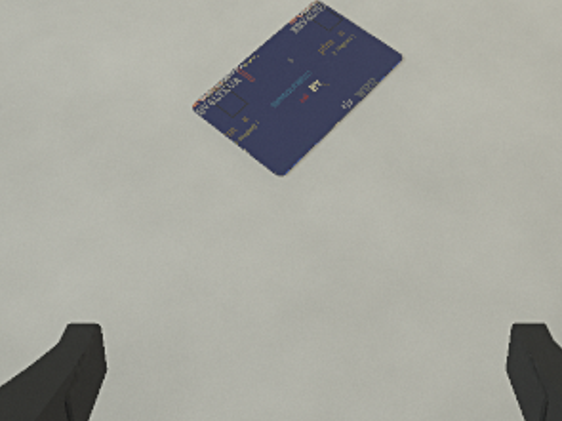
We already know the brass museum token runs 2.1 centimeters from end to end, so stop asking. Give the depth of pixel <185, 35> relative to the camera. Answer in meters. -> Somewhere near 0.338 m.
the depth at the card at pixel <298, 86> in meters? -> Depth: 0.323 m.
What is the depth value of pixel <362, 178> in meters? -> Maybe 0.303 m.
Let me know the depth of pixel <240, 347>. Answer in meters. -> I'd estimate 0.272 m.
